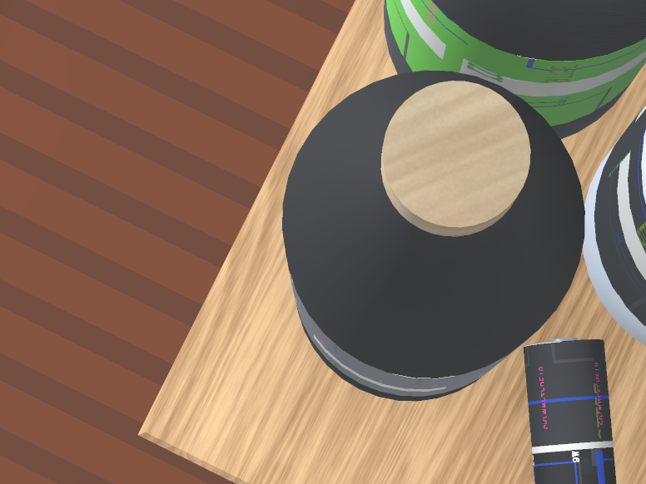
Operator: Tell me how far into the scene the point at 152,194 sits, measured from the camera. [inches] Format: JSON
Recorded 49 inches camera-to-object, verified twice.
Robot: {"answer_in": 49}
